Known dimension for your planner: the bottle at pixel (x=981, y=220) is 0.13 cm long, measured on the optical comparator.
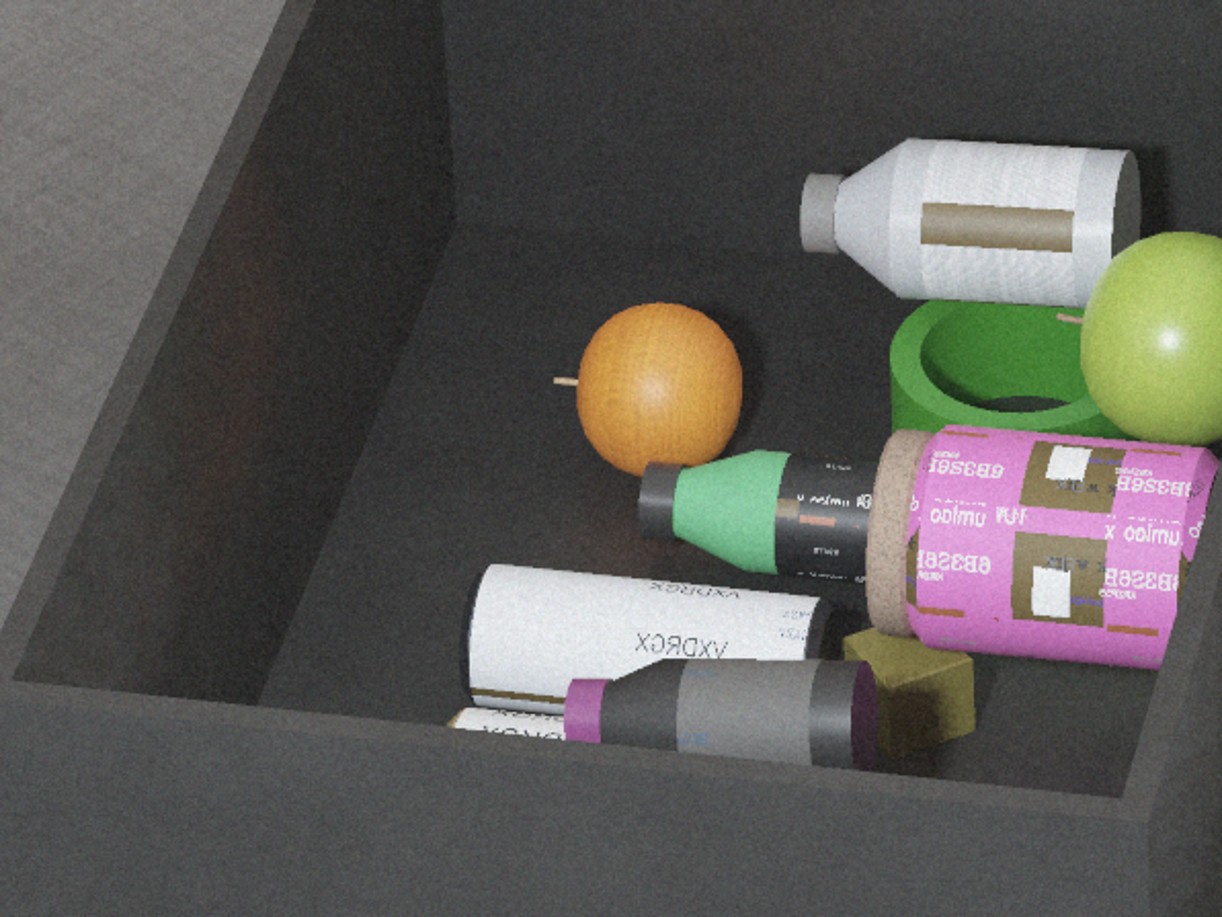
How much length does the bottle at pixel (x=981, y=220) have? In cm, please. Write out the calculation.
0.13 cm can't be right, so I'll go by the picture.
Distance from the camera ≈ 352.2 cm
Edge pixels: (800, 211), (1138, 231)
Span in the image = √((1138 - 800)² + (231 - 211)²) = 339 px
Focal length ≈ 9220 px
Real span = distance from the camera × span in the image / focal length = 352.2 × 339 / 9220 = 12.9 cm
